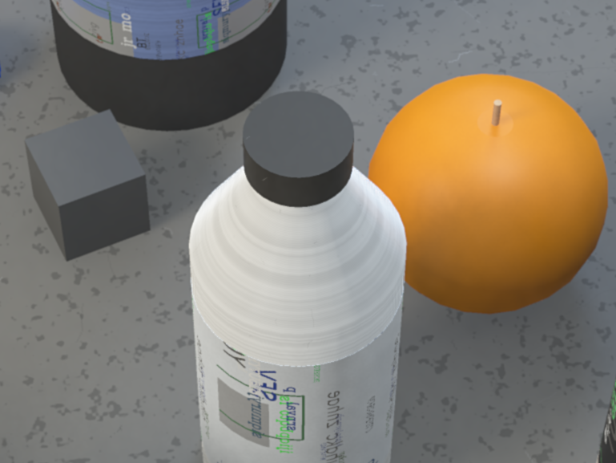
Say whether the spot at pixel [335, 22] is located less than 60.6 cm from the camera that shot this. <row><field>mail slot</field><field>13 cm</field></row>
no
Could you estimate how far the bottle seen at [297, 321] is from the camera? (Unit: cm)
58.7 cm
